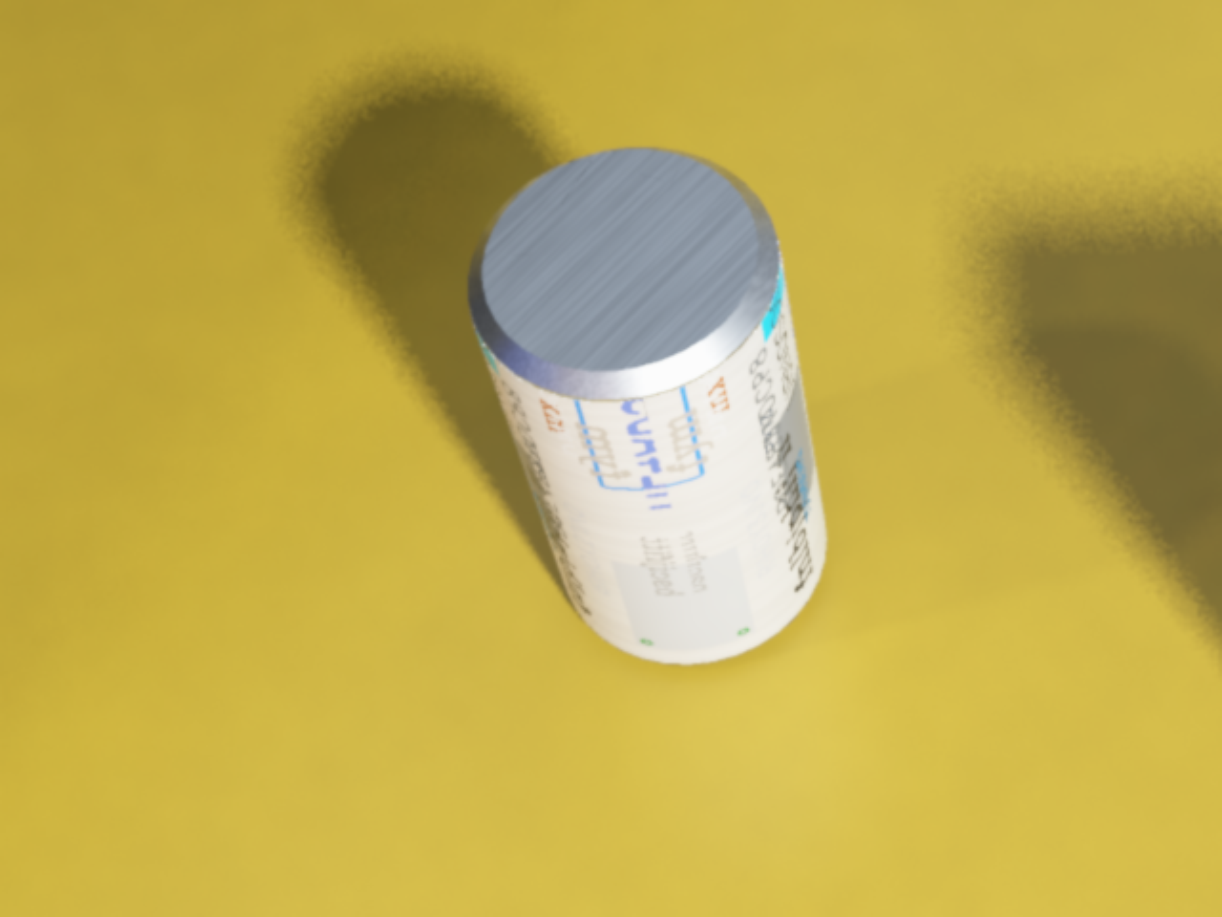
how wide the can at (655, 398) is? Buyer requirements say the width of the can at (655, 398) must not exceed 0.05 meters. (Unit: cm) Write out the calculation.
Depth ≈ 51.9 cm
Opposite edges: (513, 430), (801, 382)
Size in pixels = sqrt((801 - 513)^2 + (430 - 382)^2) = 292 px
Focal length ≈ 2400 px
True size = depth * size in pixels / focal length = 51.9 * 292 / 2400 = 6.3 cm
